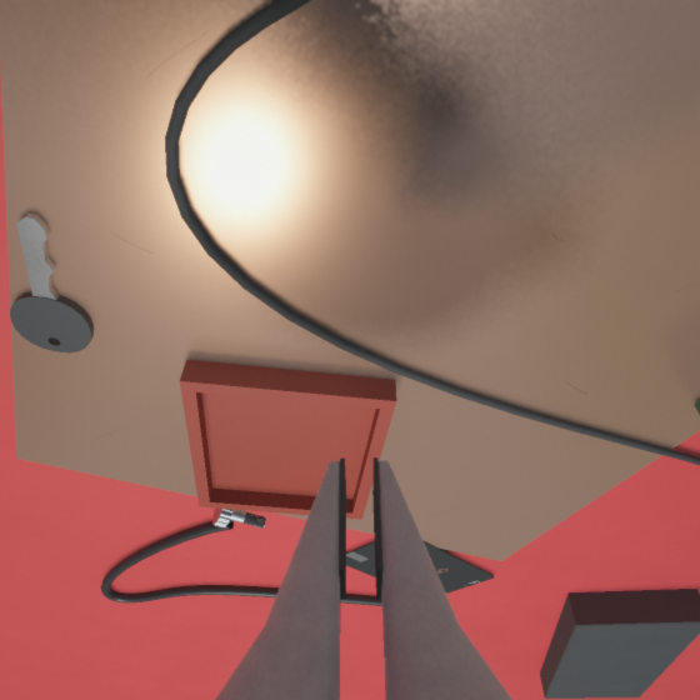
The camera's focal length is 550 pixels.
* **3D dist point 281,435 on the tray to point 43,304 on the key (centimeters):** 10
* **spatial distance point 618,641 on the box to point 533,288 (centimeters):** 30.6
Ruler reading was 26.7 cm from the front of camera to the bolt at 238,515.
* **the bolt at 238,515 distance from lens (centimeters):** 26.7
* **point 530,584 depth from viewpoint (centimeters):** 34.7
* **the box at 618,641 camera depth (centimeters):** 36
